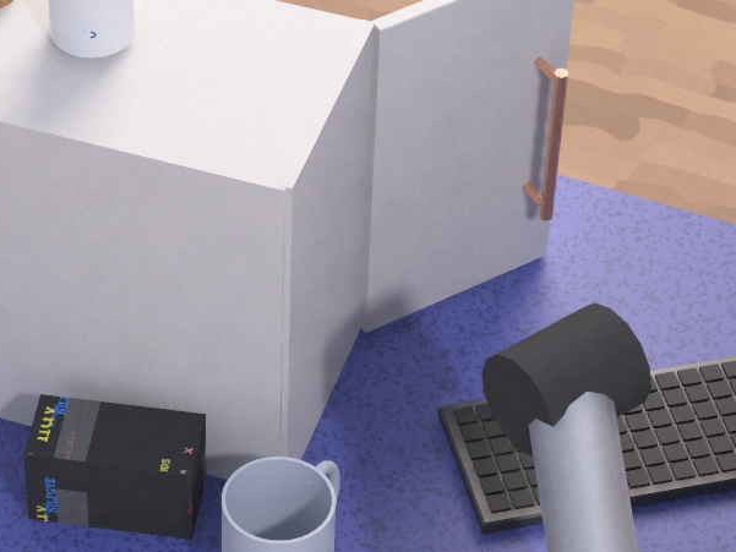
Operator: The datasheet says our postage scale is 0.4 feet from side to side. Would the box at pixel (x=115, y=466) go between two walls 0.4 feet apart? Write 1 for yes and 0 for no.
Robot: 1
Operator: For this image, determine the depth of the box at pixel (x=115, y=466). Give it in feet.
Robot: 7.5
